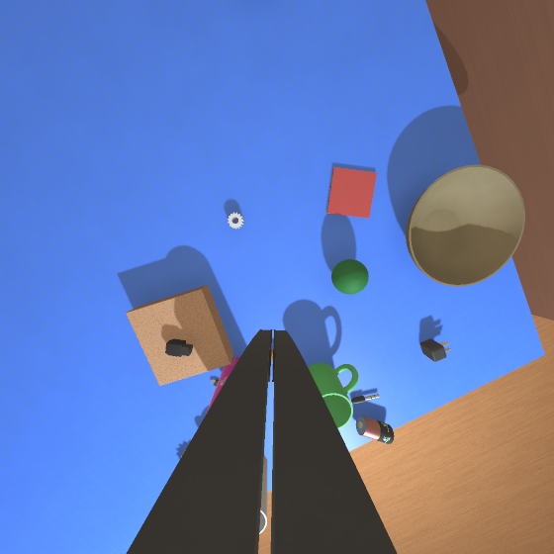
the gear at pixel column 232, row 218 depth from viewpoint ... 32.5cm
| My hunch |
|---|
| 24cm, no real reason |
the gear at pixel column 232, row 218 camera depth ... 32.5cm
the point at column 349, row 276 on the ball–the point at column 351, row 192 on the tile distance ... 14.2cm
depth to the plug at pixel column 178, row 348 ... 31.7cm
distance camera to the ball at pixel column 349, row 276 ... 30.3cm
